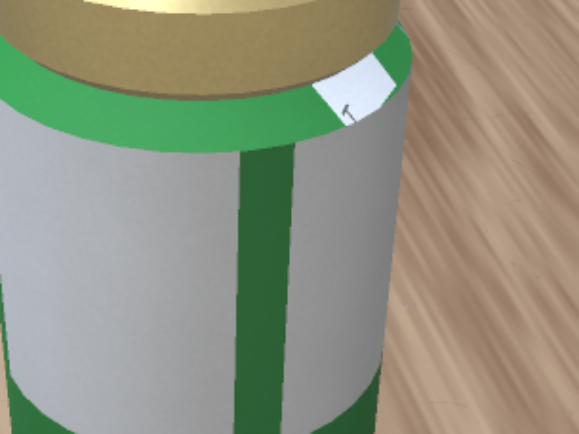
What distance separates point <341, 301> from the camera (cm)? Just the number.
20.8
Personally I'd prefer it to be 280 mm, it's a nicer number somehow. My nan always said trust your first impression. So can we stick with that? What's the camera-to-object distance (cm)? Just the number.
20.8
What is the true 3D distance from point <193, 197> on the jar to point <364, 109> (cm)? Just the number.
2.6
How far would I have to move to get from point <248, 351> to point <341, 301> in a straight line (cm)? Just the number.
1.6
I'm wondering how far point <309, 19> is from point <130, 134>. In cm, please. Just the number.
2.7
